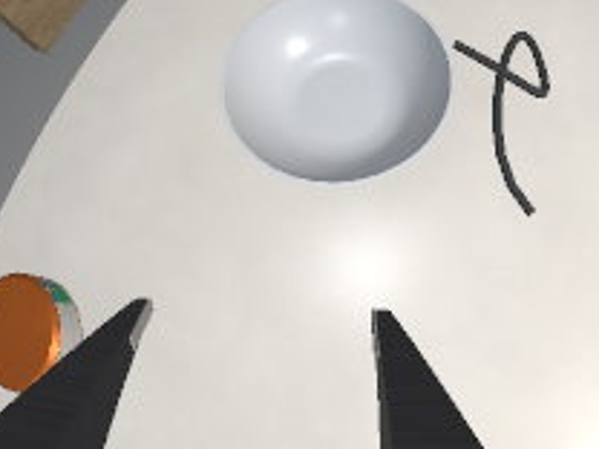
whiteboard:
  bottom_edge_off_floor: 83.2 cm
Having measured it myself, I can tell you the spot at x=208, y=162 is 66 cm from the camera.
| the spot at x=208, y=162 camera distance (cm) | 66 |
